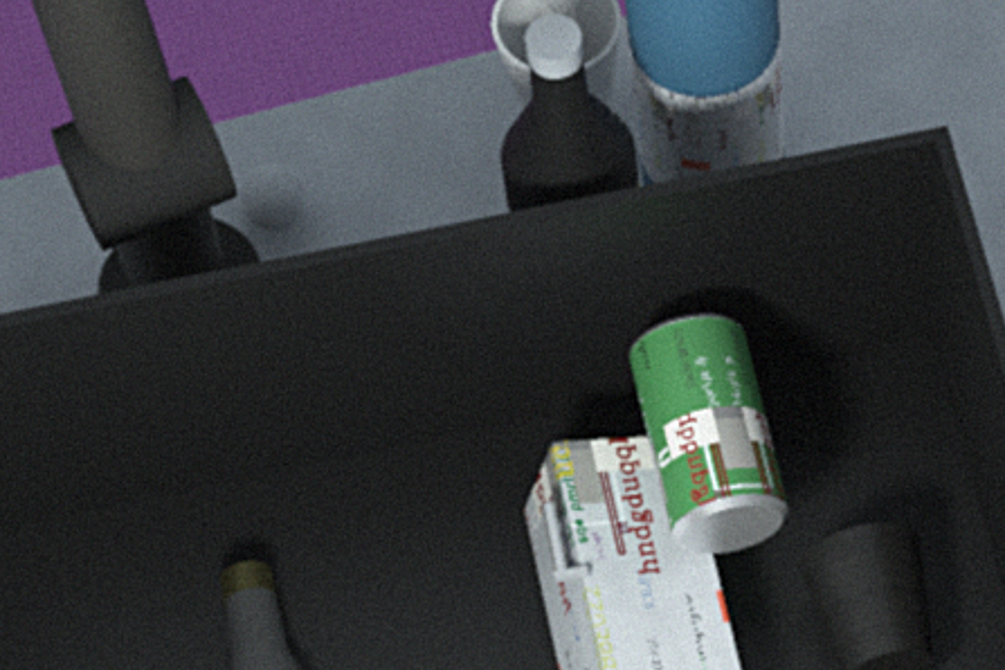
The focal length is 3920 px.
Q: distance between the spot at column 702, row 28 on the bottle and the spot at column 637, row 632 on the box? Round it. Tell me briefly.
They're about 34 centimeters apart.

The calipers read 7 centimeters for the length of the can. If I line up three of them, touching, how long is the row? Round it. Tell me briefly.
Going by the figure you gave, it's 21 centimeters.

